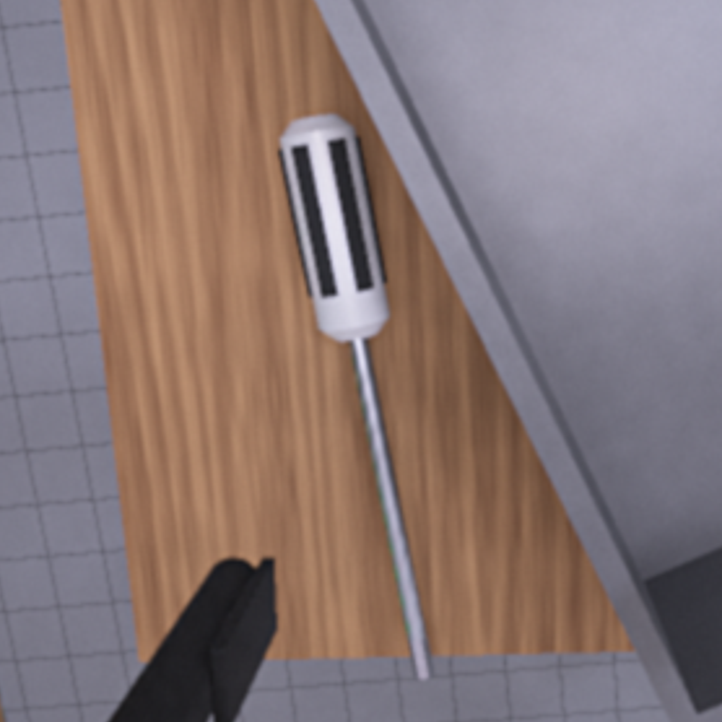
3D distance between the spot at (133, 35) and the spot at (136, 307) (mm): 58
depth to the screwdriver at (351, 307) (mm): 174
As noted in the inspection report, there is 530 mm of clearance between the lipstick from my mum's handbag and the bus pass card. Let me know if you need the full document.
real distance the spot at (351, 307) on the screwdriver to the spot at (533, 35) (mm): 67
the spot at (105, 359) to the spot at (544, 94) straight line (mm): 113
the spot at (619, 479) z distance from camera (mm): 189
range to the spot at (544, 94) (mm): 171
